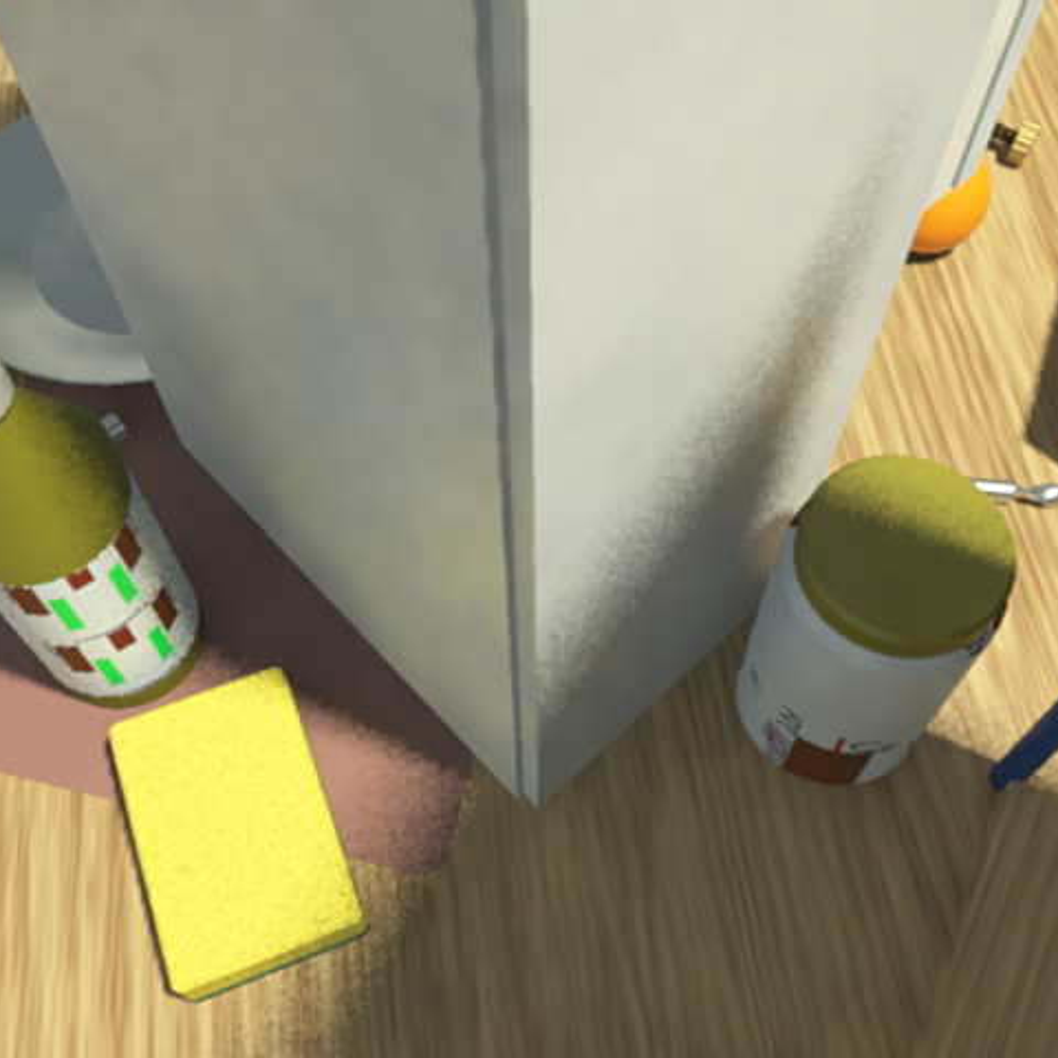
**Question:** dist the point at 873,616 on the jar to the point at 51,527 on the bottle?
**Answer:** 274 millimeters

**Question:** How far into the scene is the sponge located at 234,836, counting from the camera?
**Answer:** 497 millimeters

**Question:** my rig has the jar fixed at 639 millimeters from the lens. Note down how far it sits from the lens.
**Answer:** 639 millimeters

